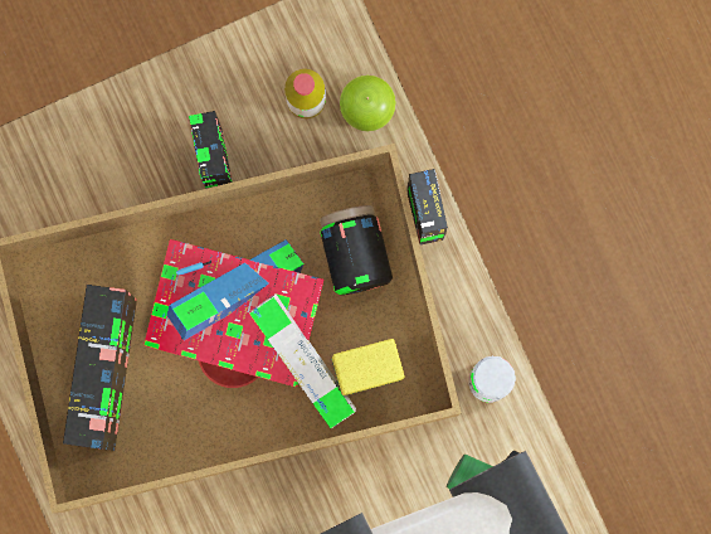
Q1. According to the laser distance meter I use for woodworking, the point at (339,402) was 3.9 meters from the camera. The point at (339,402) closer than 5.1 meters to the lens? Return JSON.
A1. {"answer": true}

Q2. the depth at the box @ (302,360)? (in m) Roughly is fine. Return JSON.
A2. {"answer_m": 3.9}

